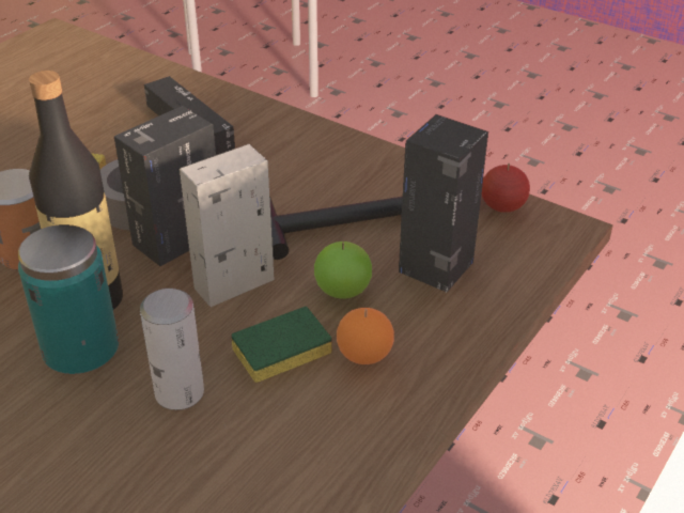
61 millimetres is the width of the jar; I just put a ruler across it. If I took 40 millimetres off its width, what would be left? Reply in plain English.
That comes to 21 millimetres.

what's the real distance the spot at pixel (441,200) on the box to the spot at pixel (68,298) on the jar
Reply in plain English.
It comes to 312 millimetres.

